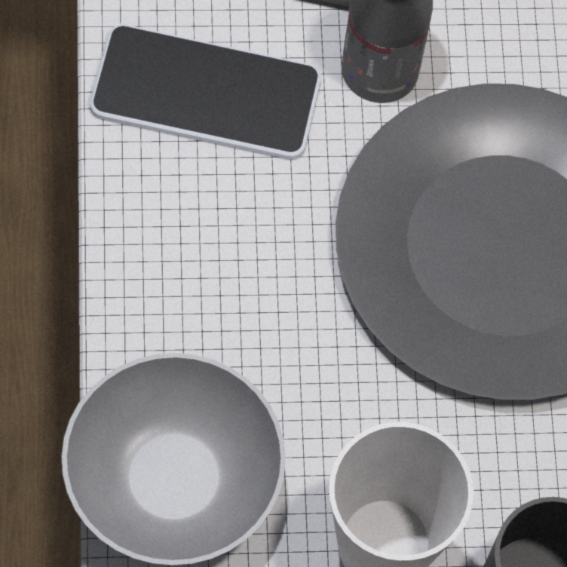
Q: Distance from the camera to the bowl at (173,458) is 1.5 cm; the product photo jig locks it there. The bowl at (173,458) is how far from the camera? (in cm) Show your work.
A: 1.5 cm can't be right, so I'll go by the picture.
Actual size ≈ 13.7 cm
Opposite edges: (96, 535), (249, 382)
Apparent size = √((249 - 96)² + (535 - 382)²) = 216 px
Focal length ≈ 2380 px
Depth = focal length · actual size / apparent size = 2380 · 13.7 / 216 = 151.0 cm
